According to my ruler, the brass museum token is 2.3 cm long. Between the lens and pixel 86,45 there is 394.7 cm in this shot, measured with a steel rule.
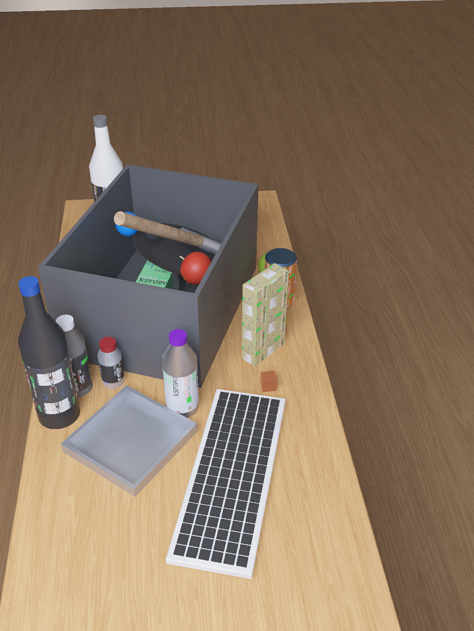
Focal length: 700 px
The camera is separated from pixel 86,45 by 394.7 cm.
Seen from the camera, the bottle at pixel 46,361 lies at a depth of 95.7 cm.
